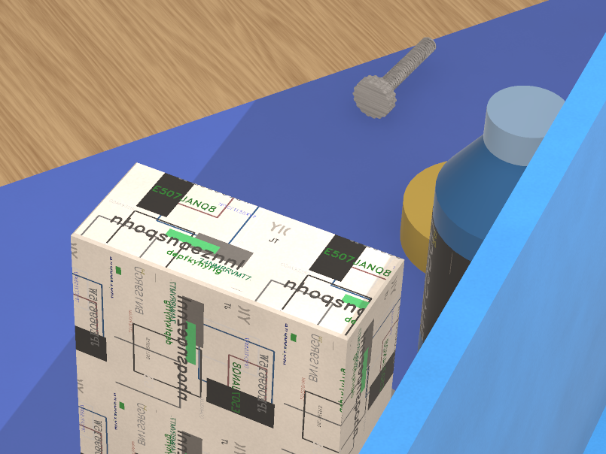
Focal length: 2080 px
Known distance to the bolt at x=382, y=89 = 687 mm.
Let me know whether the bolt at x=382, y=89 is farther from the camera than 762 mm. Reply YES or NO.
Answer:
NO
